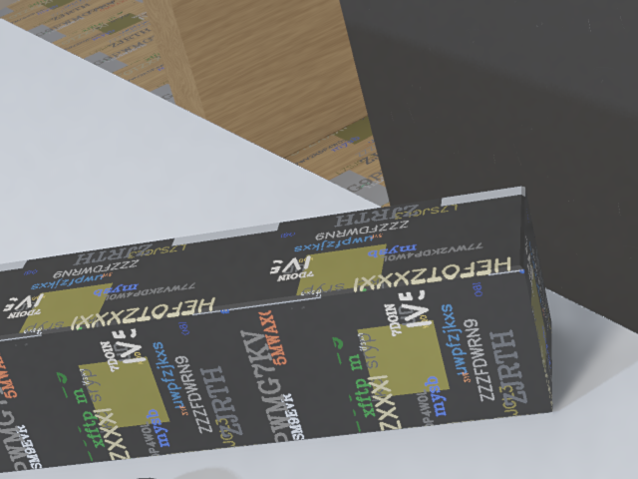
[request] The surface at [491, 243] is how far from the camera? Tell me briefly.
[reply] Seen from the camera, the surface at [491, 243] lies at a depth of 34 centimeters.
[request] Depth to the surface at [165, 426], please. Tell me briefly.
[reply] The surface at [165, 426] is at a depth of 36.6 centimeters.
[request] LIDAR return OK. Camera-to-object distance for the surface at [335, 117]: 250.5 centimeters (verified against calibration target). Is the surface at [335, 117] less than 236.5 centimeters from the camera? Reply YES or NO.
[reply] NO
